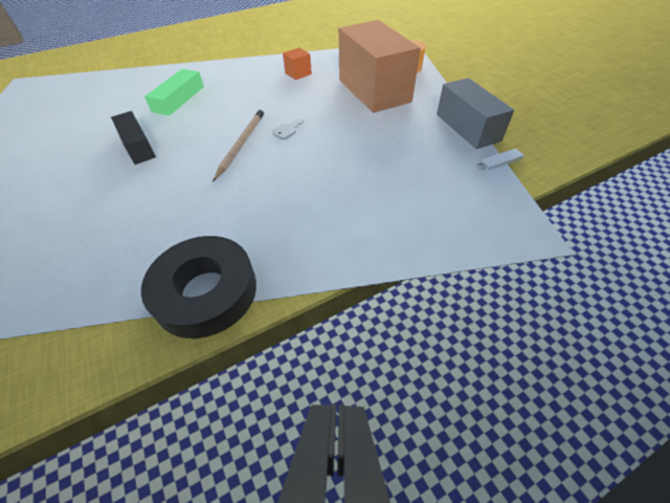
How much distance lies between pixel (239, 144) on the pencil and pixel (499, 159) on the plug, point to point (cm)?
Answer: 24.6
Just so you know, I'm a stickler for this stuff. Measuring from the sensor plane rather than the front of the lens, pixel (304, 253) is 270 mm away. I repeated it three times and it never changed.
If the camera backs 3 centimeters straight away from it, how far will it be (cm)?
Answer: 30
